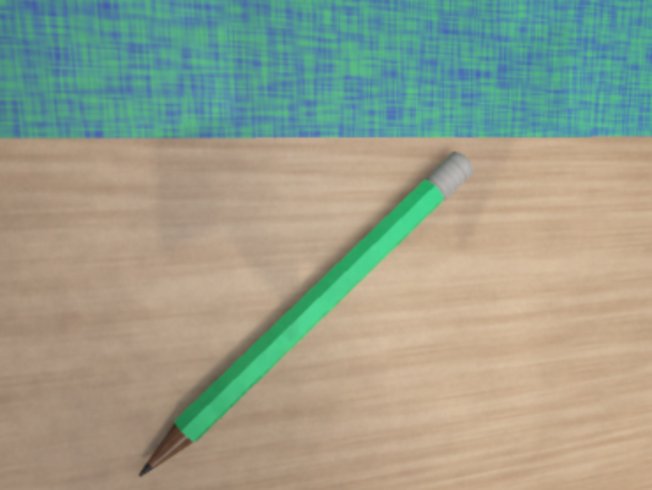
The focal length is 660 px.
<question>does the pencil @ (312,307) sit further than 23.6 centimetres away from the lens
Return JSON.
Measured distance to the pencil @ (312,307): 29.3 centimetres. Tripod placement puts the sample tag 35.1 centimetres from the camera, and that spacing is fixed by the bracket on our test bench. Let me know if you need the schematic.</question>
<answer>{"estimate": true}</answer>
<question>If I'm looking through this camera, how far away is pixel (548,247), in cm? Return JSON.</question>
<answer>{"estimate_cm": 34.5}</answer>
